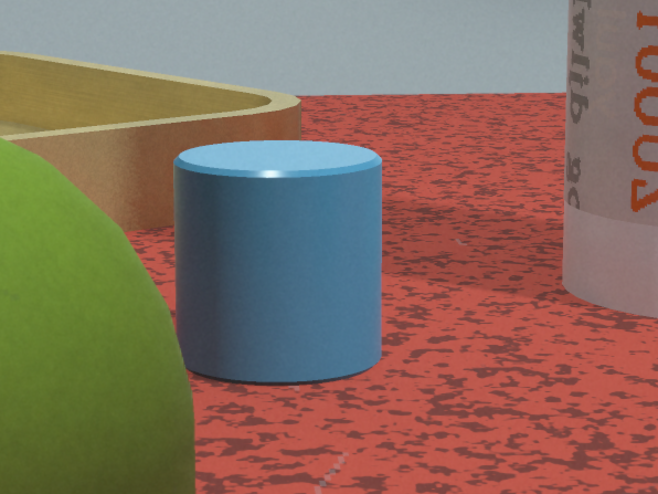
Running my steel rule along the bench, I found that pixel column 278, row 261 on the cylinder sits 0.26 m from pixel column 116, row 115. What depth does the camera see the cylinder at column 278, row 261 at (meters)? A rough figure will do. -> Depth: 0.34 m.
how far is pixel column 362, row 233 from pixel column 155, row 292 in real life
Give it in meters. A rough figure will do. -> 0.16 m
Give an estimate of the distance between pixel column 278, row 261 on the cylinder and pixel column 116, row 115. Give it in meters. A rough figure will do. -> I get 0.26 m.
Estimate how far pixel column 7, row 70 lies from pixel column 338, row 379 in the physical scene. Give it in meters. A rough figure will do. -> Straight line: 0.32 m.
